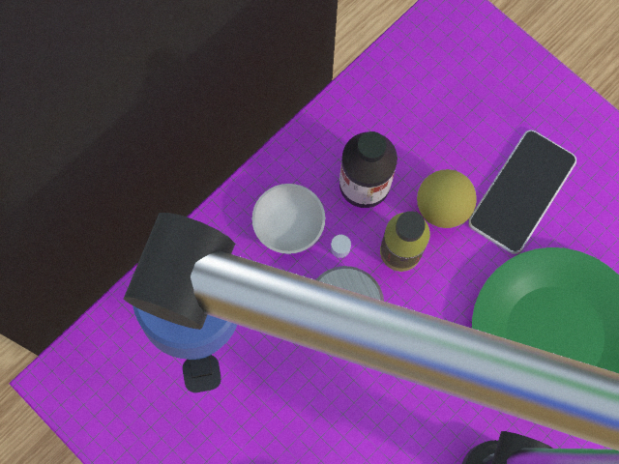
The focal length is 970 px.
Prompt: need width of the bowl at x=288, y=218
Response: 8.2 cm

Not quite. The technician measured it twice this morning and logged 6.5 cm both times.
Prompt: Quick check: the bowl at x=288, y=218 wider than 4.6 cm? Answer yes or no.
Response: yes

